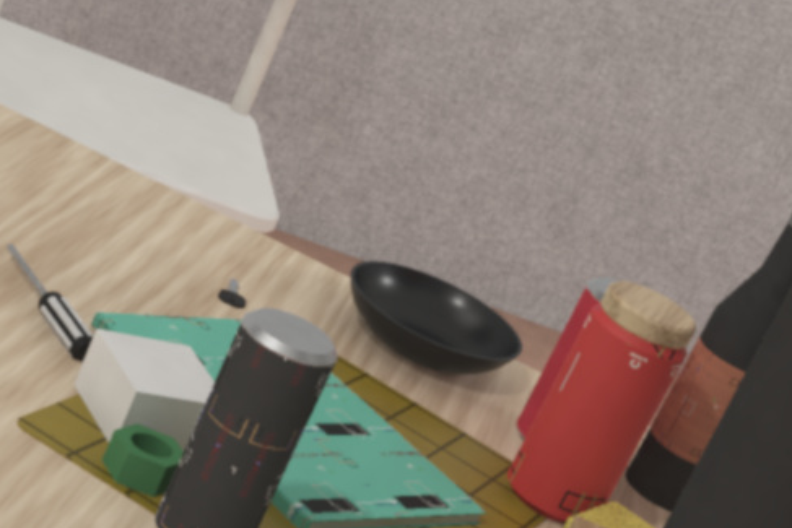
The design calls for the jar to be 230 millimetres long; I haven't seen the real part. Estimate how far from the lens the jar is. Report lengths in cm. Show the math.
Real span ~ 16.0 cm
Opposite edges: (543, 516), (659, 294)
Span in pixels = sqrt((659 - 543)**2 + (516 - 294)**2) = 250 px
Focal length ~ 2130 px
Depth = focal length * real span / span in pixels = 2130 * 16.0 / 250 = 136.3 cm
